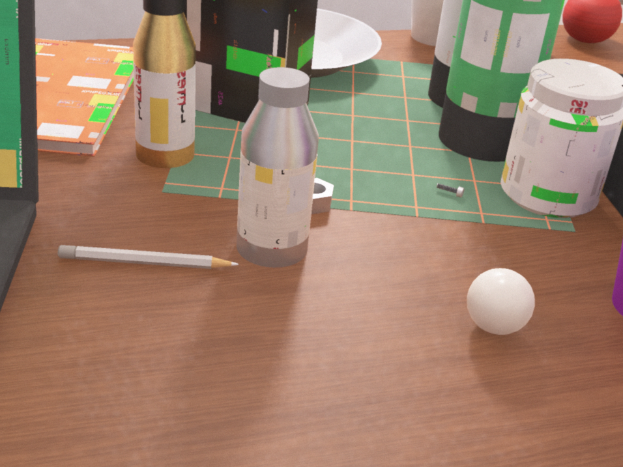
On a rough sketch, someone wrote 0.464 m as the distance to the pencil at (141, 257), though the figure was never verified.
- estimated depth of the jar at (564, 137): 0.622 m
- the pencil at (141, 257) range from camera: 0.567 m
